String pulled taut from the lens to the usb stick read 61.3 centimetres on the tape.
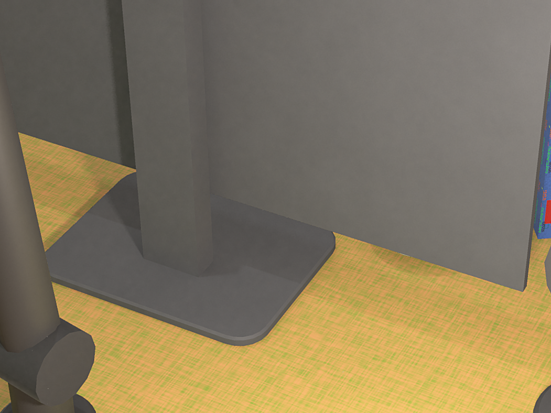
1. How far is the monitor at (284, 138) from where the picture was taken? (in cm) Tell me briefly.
Depth: 119.3 centimetres.
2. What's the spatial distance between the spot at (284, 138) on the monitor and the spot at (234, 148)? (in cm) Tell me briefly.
About 5.2 centimetres, straight-line.
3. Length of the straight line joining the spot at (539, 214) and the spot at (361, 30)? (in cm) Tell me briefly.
About 31.6 centimetres apart.
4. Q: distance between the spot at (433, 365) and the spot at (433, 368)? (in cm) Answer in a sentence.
I get 0.3 centimetres.
